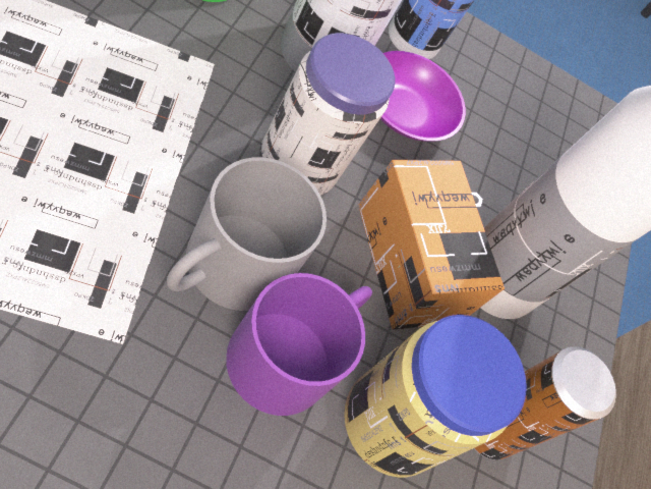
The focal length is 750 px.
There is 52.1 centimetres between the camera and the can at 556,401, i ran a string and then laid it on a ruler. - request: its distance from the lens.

52.1 centimetres.

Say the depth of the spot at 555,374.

52.2 centimetres.

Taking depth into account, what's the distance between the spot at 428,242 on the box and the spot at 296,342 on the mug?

13.4 centimetres.

